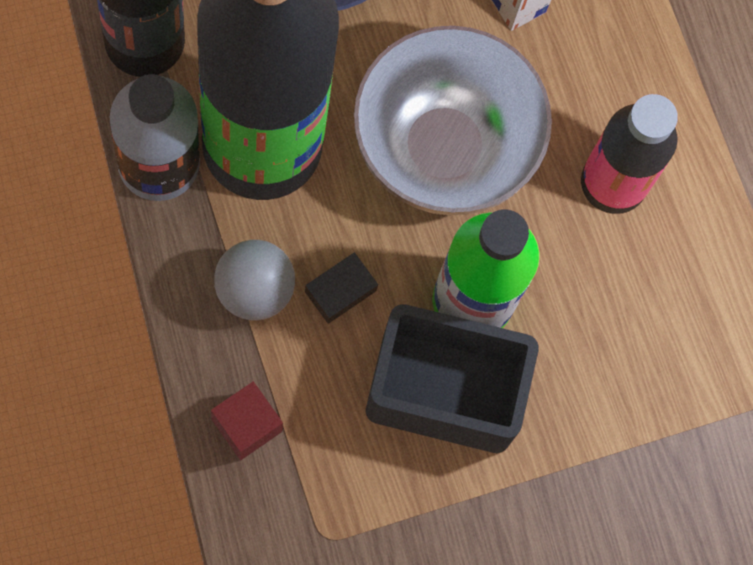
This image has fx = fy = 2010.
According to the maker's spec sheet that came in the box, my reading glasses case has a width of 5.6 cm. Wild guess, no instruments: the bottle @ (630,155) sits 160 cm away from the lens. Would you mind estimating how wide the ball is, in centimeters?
6 cm
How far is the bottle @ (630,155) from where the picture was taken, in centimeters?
134 cm
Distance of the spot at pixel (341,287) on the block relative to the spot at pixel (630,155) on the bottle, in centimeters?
22 cm
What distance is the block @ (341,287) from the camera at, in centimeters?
142 cm
